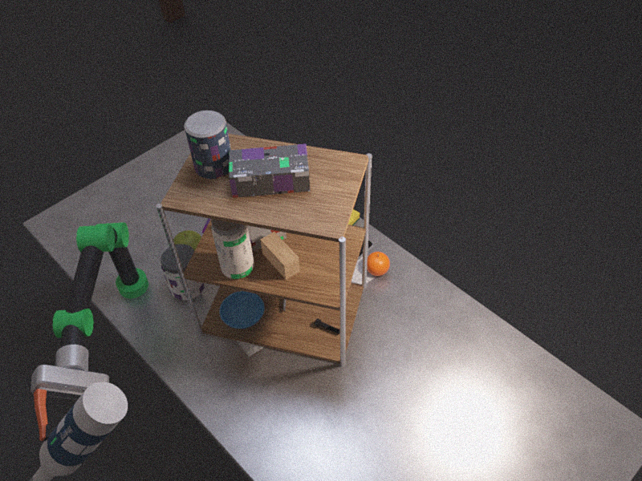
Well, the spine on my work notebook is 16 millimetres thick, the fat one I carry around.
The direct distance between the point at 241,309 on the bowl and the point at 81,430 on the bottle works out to 536 millimetres.
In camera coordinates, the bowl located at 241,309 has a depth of 1496 millimetres.
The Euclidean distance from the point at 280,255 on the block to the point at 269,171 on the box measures 217 millimetres.
